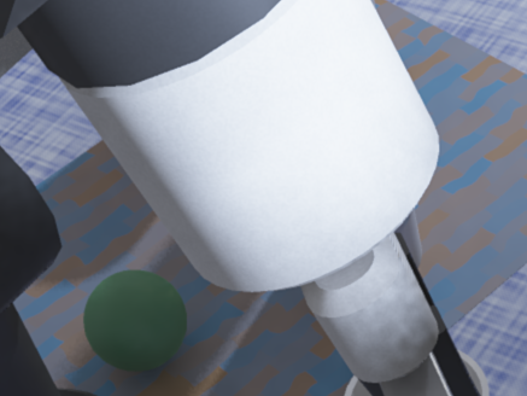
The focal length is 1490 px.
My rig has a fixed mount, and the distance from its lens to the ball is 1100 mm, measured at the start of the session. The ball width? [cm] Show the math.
Distance from the camera = 110.0 cm (from the question)
Edge pixels: (83, 320), (186, 320)
Size in pixels = 186 - 83 = 103 px
True size = distance from the camera * size in pixels / focal length = 110.0 * 103 / 1490 = 7.6 cm
